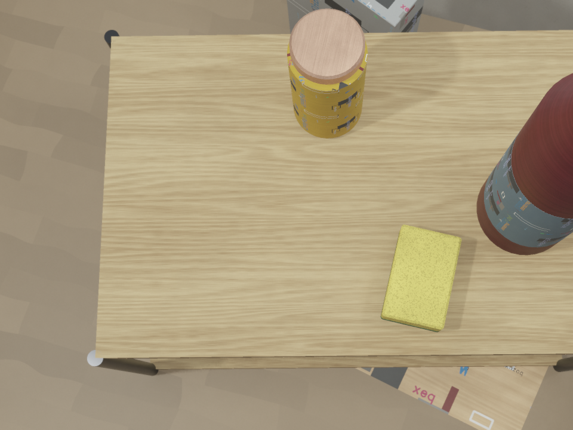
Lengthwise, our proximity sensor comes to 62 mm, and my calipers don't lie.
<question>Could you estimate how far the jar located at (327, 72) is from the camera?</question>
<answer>659 mm</answer>
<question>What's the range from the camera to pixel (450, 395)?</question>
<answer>987 mm</answer>
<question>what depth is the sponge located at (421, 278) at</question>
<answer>738 mm</answer>
